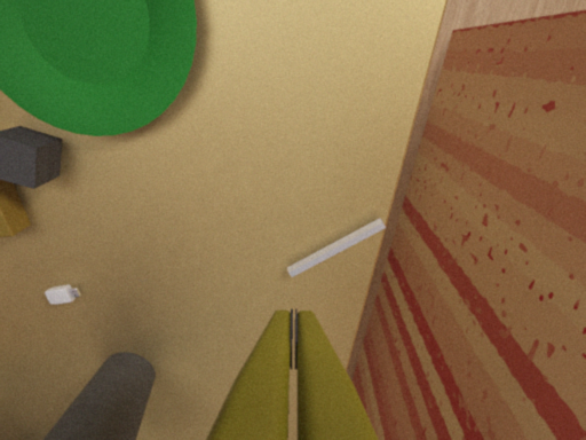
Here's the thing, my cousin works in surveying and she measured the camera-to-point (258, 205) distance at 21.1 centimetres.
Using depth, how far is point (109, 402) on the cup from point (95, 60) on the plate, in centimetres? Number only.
18.5
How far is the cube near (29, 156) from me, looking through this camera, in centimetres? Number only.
17.9
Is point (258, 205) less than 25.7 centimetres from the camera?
Yes
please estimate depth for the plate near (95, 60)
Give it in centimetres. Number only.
17.9
